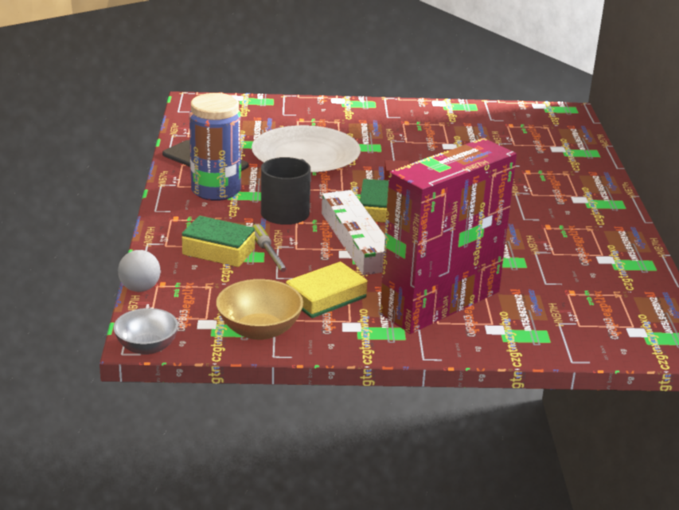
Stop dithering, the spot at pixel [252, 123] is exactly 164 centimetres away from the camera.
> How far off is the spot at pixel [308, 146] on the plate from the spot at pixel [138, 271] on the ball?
42 centimetres
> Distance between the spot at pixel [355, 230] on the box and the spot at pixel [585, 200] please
33 centimetres
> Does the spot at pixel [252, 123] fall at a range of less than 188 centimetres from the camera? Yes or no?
yes
